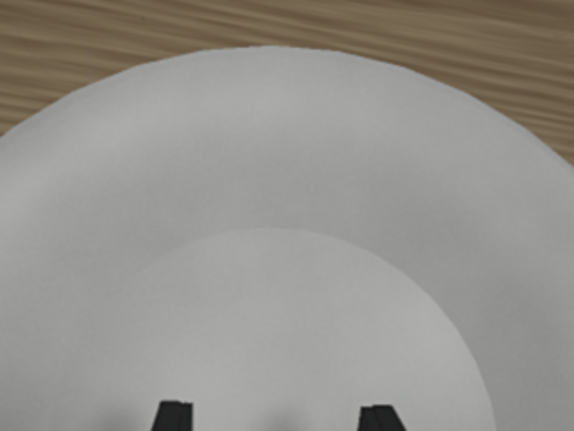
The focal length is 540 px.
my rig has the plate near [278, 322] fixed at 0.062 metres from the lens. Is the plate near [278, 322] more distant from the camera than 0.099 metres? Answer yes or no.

no

